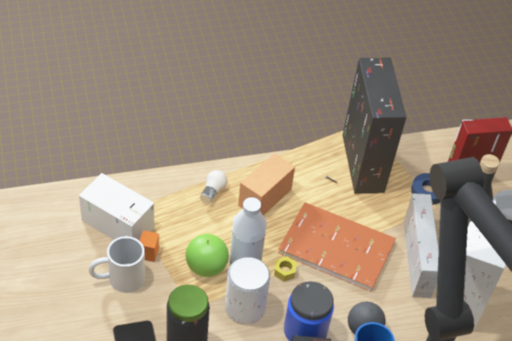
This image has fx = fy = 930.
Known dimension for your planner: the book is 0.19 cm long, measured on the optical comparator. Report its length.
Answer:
Roughly 0.19 m. The 0.19 cm figure must have the wrong number or unit.
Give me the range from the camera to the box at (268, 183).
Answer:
1.79 m
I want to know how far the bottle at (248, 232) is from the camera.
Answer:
1.64 m
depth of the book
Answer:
1.77 m
